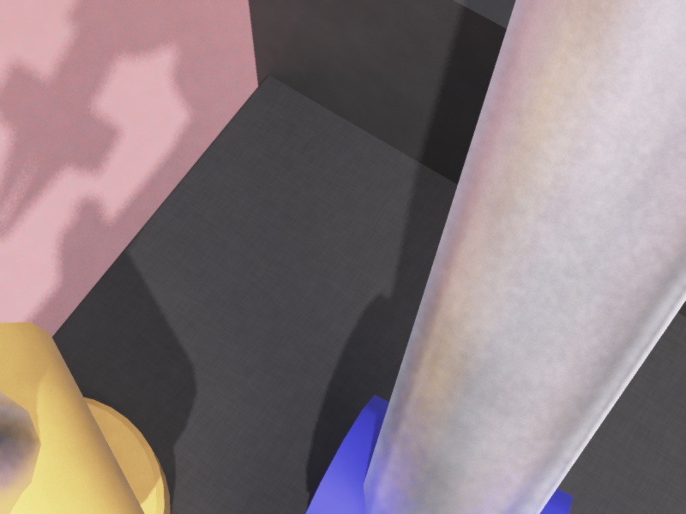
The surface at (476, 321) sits 35 cm from the camera.
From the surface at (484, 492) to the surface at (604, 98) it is 22 cm.
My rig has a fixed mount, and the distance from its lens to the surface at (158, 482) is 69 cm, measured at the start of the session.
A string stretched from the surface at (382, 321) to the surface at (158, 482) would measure 19 cm.
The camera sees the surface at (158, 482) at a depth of 69 cm.
